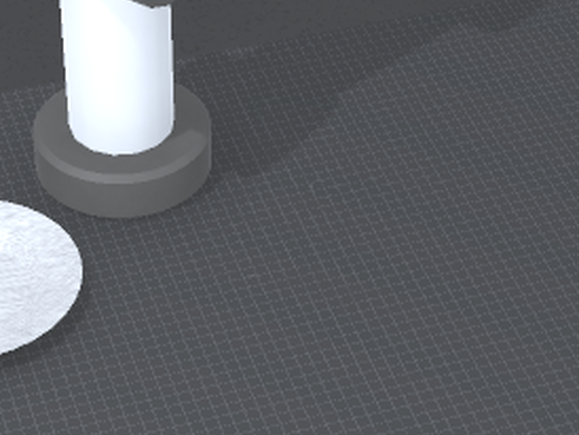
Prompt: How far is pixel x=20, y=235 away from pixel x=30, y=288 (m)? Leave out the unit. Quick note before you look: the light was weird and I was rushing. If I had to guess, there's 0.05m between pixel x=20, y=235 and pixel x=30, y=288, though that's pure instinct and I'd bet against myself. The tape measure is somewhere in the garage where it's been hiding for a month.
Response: 0.04

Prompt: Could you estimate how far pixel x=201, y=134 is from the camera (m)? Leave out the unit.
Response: 1.38

